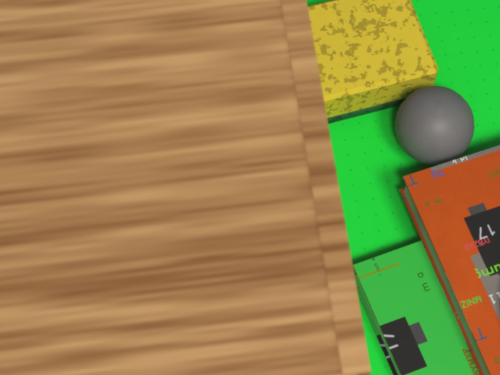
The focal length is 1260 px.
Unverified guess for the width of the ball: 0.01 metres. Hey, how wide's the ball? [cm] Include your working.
Depth ≈ 62.6 cm
Endpoints: (397, 137), (472, 112)
Size in pixels = sqrt((472 - 397)^2 + (137 - 112)^2) = 79 px
Real size = depth * size in pixels / focal length = 62.6 * 79 / 1260 = 3.9 cm
